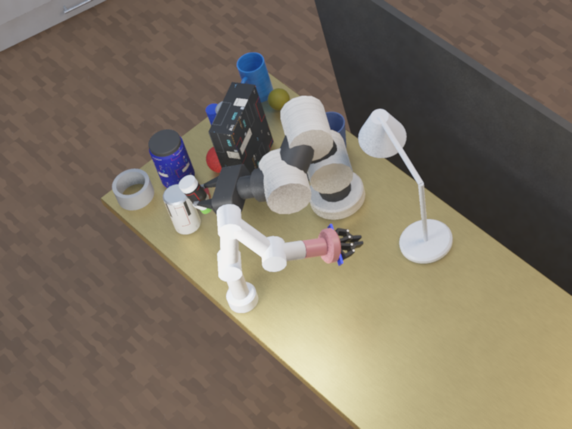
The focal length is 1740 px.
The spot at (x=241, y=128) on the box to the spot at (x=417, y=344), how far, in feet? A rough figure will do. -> Close to 2 feet.
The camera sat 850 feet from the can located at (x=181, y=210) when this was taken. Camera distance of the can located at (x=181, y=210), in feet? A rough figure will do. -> About 14 feet, going by the photo. Is 850 feet a typo?
